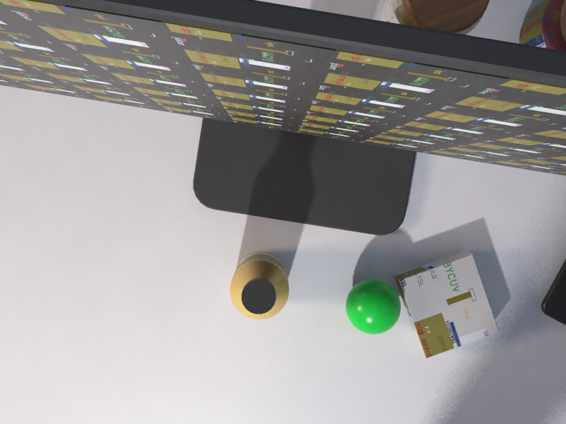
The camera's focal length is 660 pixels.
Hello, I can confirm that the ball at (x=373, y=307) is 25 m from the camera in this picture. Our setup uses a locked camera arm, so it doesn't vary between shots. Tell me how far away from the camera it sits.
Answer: 25 m can't be right. It looks like about 25 inches.
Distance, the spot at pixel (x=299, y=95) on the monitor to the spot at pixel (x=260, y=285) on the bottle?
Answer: Roughly 11.6 inches.
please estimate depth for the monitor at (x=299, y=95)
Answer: Roughly 11.8 inches.
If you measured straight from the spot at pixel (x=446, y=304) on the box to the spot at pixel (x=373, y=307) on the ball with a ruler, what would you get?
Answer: Roughly 3.2 inches.
